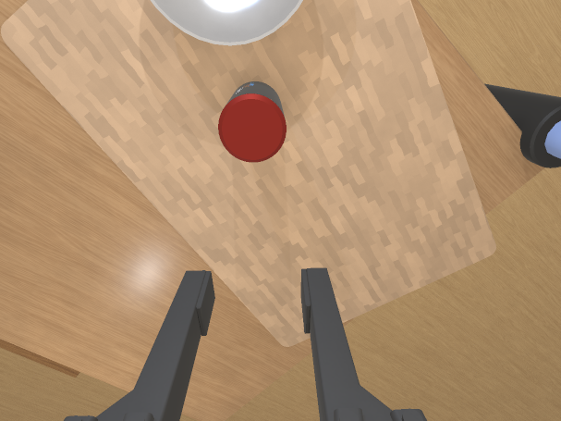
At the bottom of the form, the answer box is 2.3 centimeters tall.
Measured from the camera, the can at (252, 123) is 30.3 centimeters away.
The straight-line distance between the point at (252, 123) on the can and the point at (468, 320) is 208.4 centimeters.
